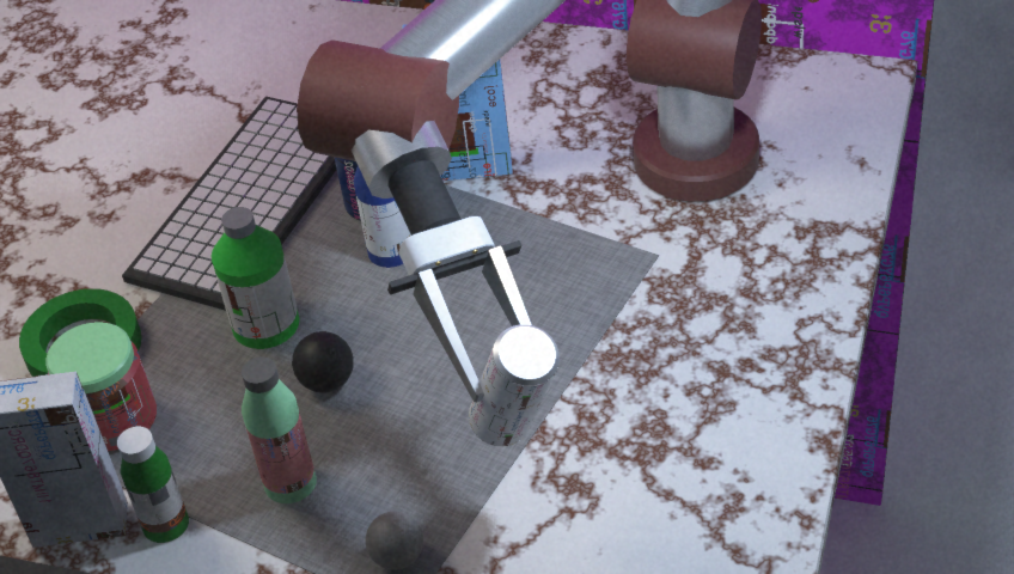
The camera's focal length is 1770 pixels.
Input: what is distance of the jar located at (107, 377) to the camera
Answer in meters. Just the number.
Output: 1.59
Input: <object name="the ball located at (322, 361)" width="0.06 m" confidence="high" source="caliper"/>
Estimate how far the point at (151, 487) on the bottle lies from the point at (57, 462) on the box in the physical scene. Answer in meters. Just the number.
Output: 0.09
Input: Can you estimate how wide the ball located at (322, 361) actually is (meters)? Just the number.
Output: 0.06
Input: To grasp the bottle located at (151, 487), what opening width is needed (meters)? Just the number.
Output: 0.04
